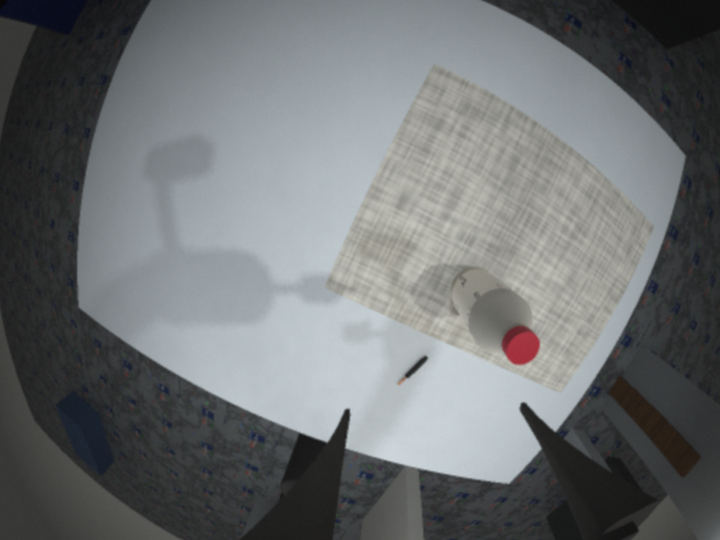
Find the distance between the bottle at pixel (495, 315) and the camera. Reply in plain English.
The range from the camera to the bottle at pixel (495, 315) is 233 mm.
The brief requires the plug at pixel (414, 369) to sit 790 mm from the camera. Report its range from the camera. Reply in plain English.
The plug at pixel (414, 369) sits 385 mm from the camera.
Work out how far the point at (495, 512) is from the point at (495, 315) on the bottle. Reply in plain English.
Measured point to point, the point at (495, 315) on the bottle and the point at (495, 512) are 2321 mm apart.
